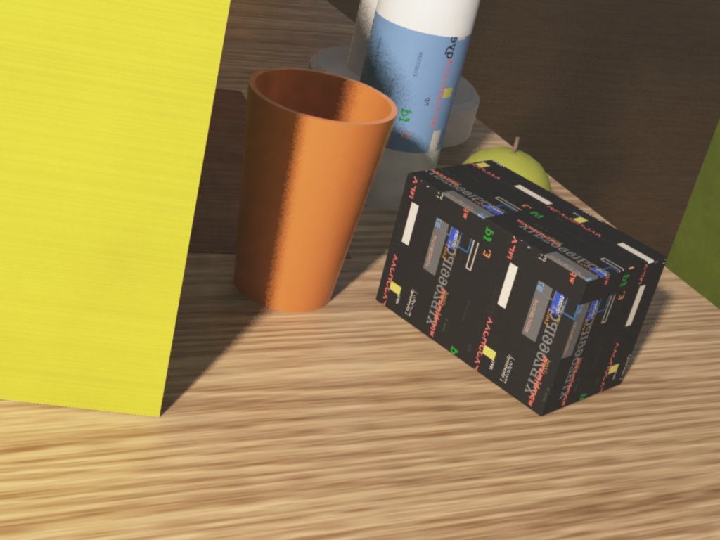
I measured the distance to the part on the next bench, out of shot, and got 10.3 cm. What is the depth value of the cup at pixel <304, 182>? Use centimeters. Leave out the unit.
56.3
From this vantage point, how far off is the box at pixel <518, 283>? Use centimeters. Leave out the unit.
56.2
